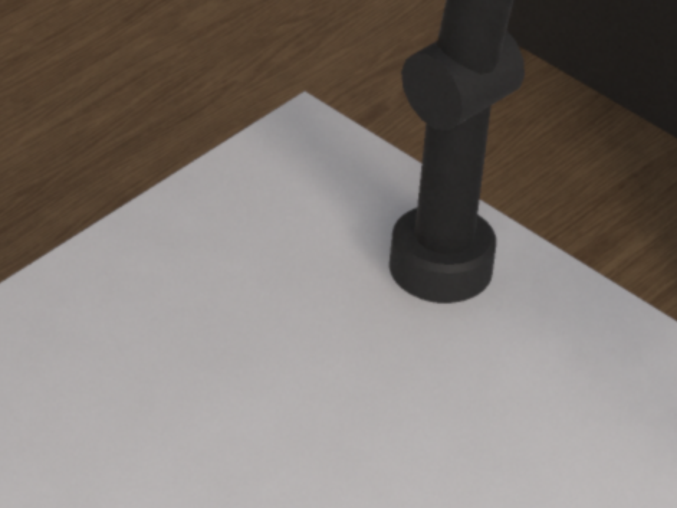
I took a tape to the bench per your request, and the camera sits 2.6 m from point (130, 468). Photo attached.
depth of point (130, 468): 2.6 m
